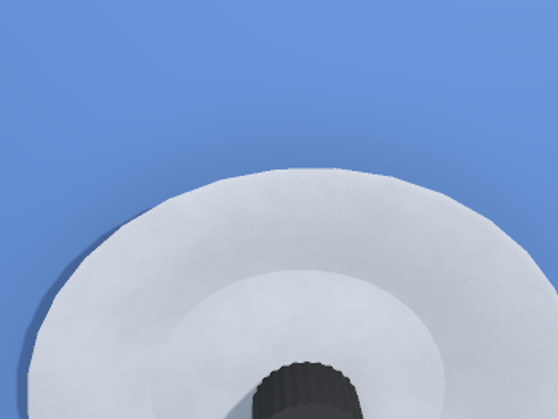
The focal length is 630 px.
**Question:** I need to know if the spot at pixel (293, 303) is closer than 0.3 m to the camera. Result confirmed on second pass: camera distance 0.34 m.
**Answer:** No.

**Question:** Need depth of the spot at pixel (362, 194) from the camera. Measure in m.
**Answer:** 0.3 m.

